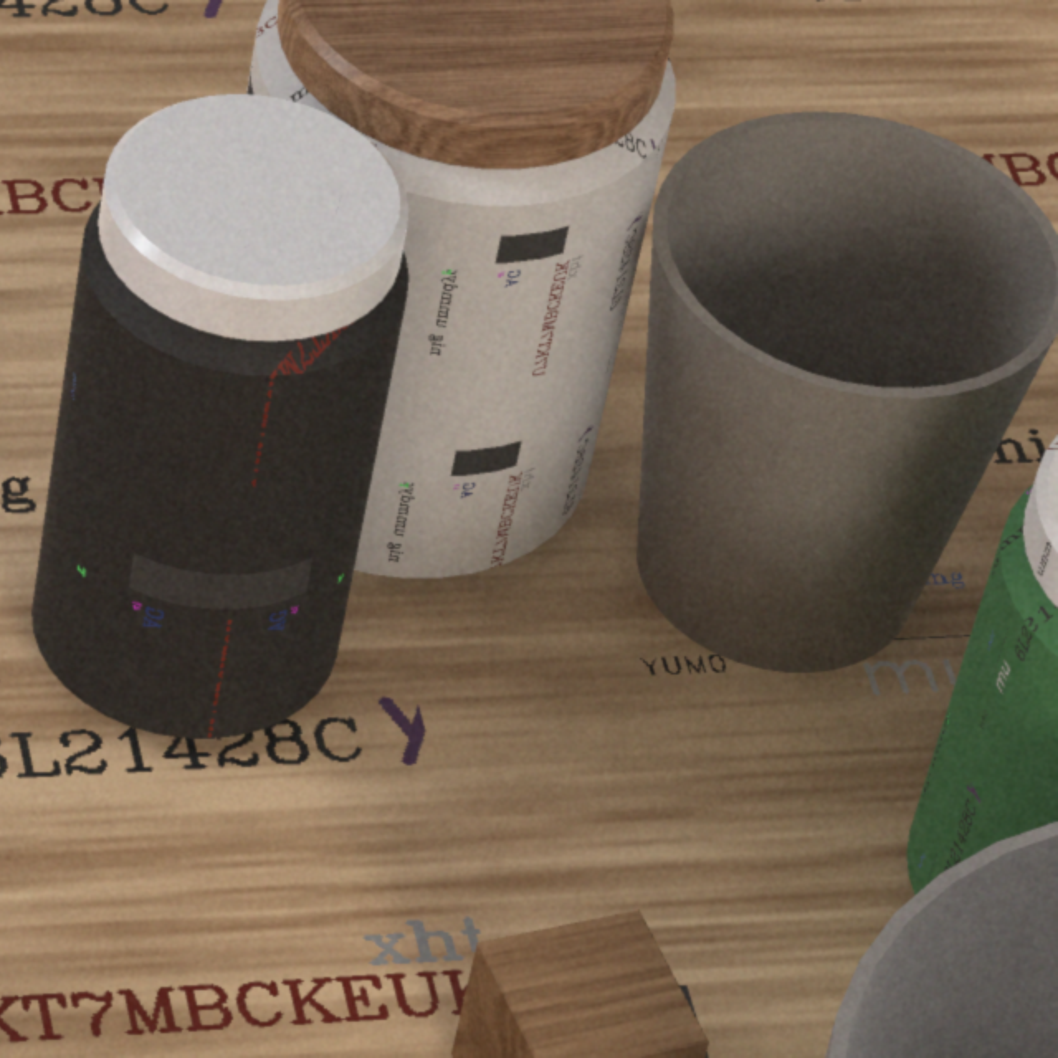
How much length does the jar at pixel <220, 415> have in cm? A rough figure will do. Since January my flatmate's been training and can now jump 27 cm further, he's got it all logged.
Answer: 14 cm
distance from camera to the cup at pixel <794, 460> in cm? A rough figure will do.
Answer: 115 cm
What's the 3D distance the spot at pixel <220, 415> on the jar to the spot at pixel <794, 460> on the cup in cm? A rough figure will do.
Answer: 13 cm
